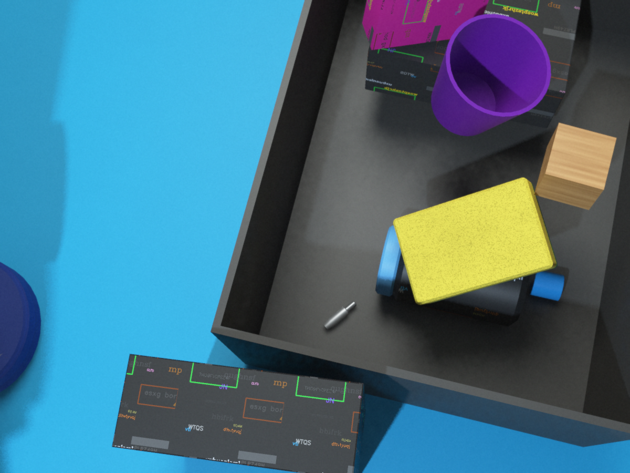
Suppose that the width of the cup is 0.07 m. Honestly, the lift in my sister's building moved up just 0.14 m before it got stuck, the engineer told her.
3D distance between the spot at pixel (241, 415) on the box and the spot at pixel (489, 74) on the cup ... 0.26 m
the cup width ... 0.07 m
